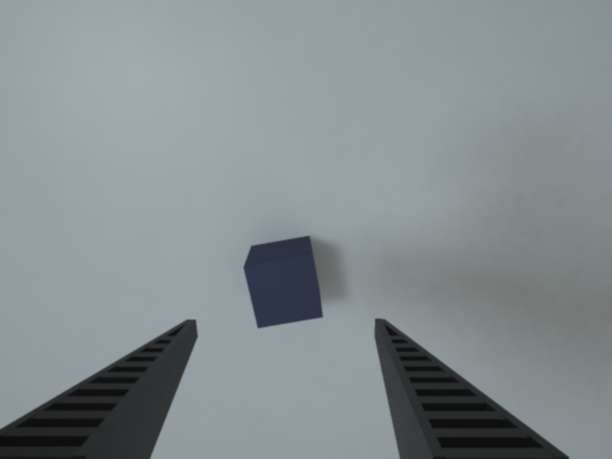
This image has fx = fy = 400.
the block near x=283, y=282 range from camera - 0.249 m.
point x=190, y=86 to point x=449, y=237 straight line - 0.207 m.
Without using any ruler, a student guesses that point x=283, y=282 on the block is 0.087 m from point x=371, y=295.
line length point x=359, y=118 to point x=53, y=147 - 0.206 m.
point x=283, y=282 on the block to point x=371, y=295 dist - 0.083 m.
